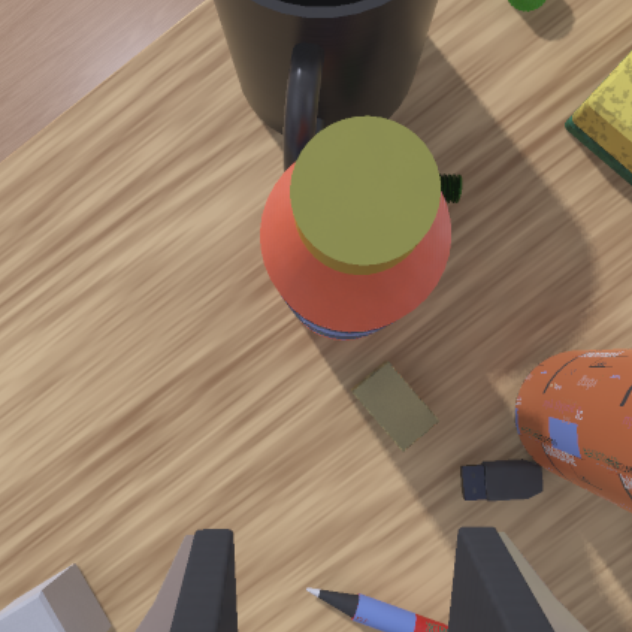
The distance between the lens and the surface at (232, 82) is 10 inches.
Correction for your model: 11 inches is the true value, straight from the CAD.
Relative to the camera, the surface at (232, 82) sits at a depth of 11 inches.
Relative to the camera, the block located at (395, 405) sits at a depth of 10 inches.
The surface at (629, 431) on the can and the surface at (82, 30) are 63 inches apart.
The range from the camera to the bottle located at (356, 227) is 5 inches.
